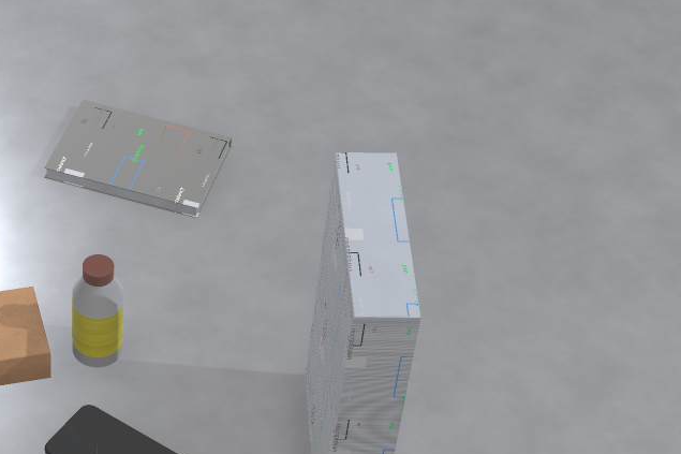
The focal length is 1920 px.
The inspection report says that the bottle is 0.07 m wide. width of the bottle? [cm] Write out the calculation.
Actual span = 7.0 cm (from the question)
There's nothing to calculate: the width is 7.0 cm.
